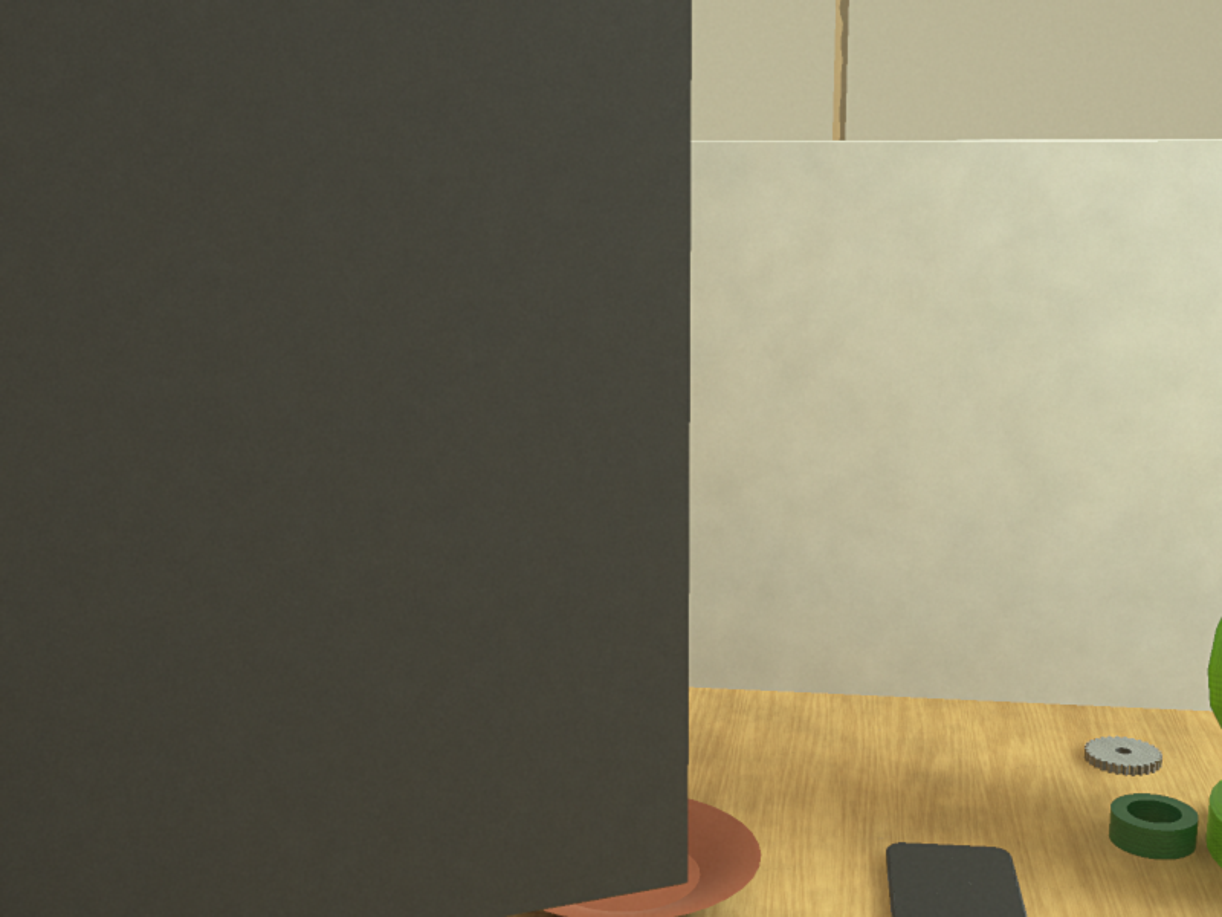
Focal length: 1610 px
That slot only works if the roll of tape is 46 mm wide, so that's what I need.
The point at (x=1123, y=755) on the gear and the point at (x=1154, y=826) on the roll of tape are 130 mm apart.
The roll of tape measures 49 mm across.
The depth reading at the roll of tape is 957 mm.
